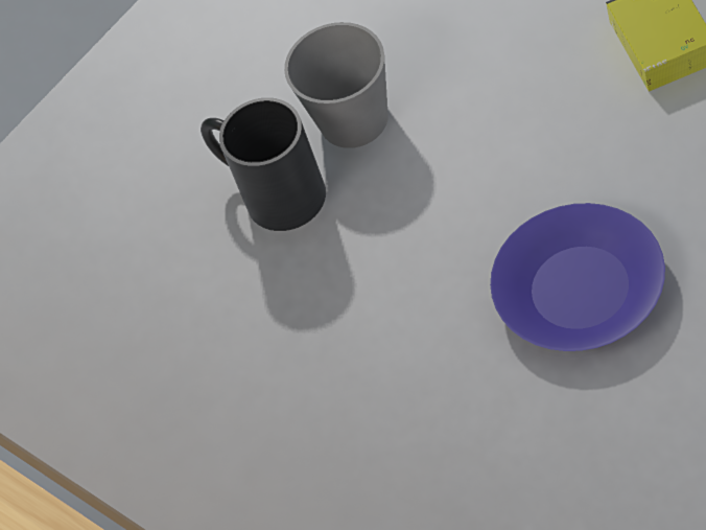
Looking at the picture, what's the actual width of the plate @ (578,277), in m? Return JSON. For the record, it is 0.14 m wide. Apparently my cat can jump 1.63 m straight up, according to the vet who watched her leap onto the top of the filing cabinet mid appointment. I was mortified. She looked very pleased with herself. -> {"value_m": 0.14}
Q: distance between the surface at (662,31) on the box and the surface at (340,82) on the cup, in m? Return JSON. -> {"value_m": 0.28}
